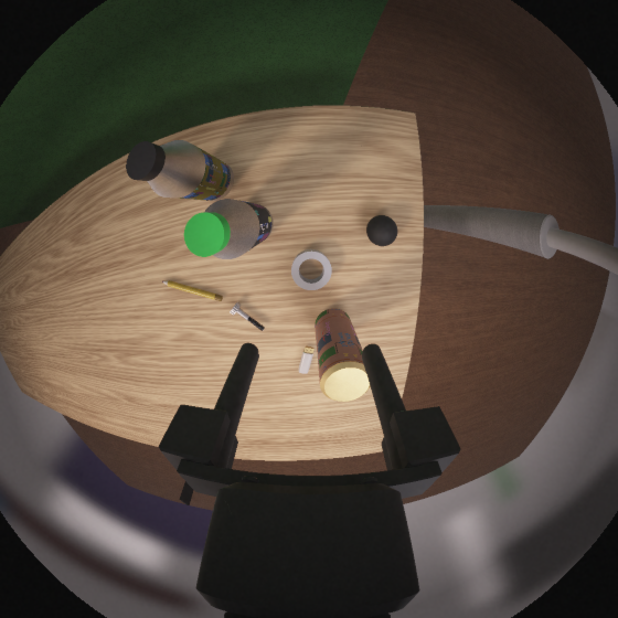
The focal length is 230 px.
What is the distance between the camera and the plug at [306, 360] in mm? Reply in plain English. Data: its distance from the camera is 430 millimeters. The z-distance from the camera to the plug at [306, 360] is 430 millimetres.
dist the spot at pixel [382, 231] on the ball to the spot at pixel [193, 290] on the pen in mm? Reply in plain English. Between the spot at pixel [382, 231] on the ball and the spot at pixel [193, 290] on the pen, the distance is 326 millimetres.
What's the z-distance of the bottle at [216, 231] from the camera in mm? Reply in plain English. The distance between the lens and the bottle at [216, 231] is 164 millimetres.
